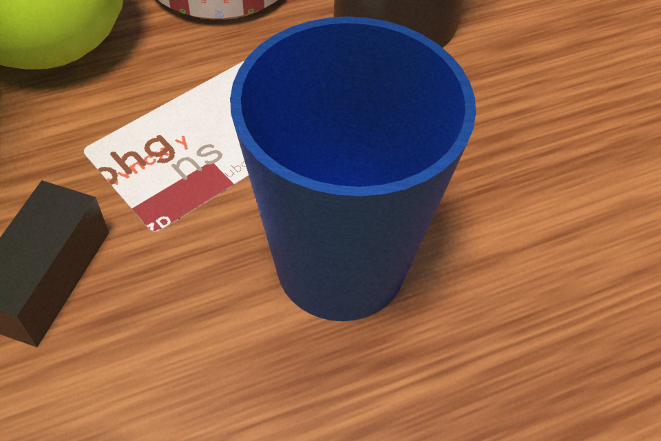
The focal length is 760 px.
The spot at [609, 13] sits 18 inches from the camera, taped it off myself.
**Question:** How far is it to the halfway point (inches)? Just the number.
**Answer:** 9

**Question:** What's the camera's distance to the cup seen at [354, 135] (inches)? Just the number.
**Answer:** 13

